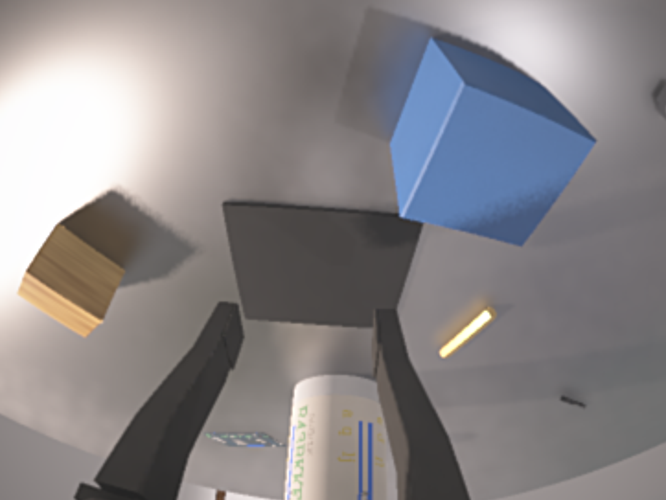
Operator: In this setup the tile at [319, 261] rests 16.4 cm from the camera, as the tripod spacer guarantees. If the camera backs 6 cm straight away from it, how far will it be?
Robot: 22.4 cm
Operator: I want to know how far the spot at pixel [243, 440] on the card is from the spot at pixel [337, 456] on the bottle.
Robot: 23.3 cm
